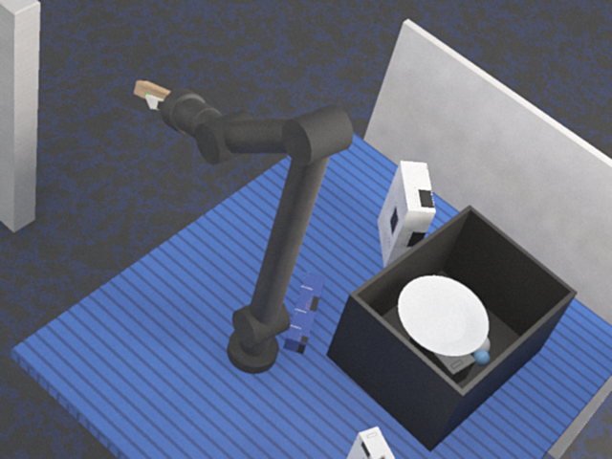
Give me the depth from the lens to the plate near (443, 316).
2.29m.

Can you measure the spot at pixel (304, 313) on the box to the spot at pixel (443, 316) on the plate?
0.3m.

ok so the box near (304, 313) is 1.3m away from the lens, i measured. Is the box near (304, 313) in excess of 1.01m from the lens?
Yes.

